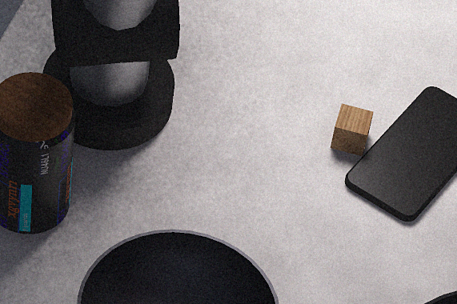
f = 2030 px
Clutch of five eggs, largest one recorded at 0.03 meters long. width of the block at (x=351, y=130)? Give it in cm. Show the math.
Distance ≈ 178.9 cm
Edges: (335, 125), (367, 133)
Span in the image = sqrt((367 - 335)^2 + (133 - 125)^2) = 33 px
Actual span = distance * span in the image / focal length = 178.9 * 33 / 2030 = 2.9 cm
